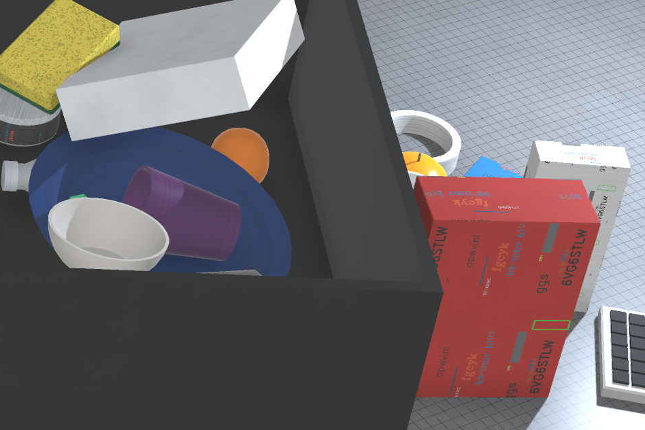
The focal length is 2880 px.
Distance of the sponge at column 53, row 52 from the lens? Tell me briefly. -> 281 cm or so.
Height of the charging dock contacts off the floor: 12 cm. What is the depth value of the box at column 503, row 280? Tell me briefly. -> 268 cm.
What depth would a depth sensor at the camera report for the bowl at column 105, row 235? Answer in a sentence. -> Its depth is about 265 cm.
